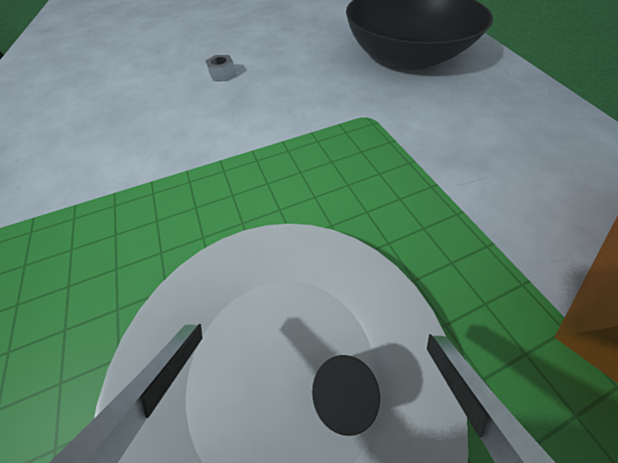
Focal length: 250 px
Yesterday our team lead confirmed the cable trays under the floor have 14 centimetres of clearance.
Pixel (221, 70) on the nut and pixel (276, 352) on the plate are 33 centimetres apart.
